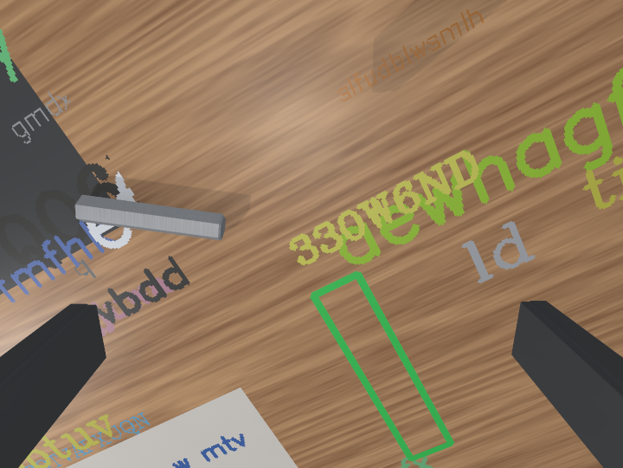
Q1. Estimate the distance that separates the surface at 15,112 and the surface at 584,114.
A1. Just about 19 cm.

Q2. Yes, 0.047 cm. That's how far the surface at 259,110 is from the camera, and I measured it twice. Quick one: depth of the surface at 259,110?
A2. It looks closer to 13.3 cm, so I'd double-check that 0.047 cm.

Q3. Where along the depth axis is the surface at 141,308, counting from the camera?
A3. The depth is 15.7 cm.

